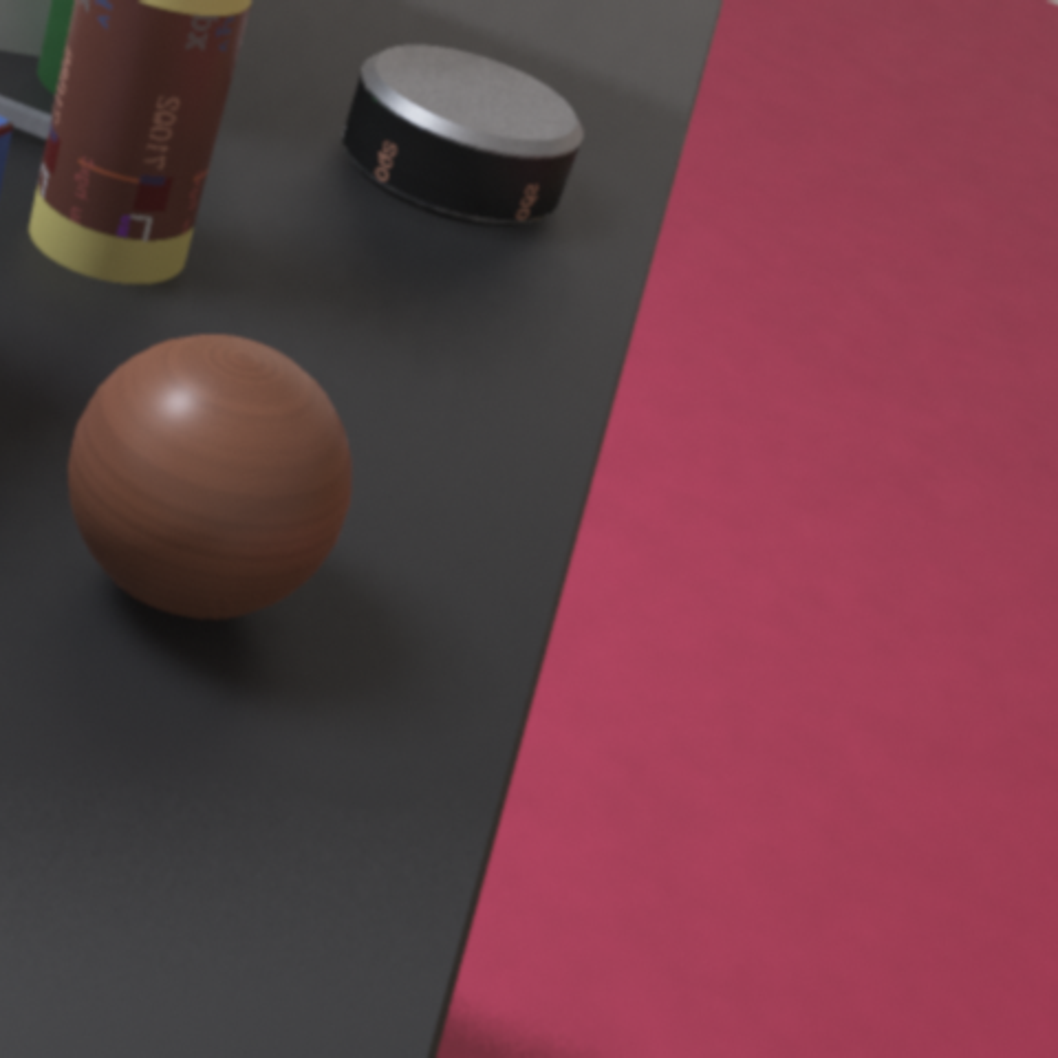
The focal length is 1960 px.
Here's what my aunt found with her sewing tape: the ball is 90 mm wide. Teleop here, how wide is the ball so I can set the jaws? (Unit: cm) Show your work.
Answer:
Physical size = 9.0 cm, as given
No estimate is needed, so the answer is 9.0 cm.
